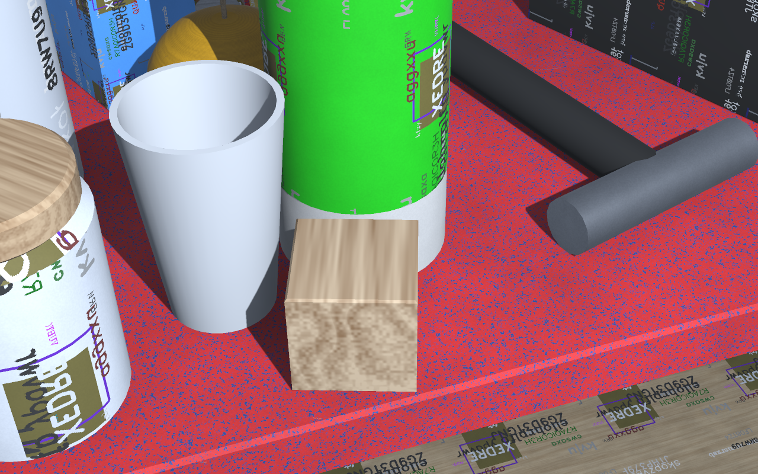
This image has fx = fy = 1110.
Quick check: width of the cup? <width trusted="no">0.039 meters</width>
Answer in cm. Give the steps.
Distance from the camera ~ 42.6 cm
Opposite edges: (141, 217), (281, 172)
Size in the image = sqrt((281 - 141)**2 + (217 - 172)**2) = 147 px
Actual size = distance from the camera * size in the image / focal length = 42.6 * 147 / 1110 = 5.6 cm
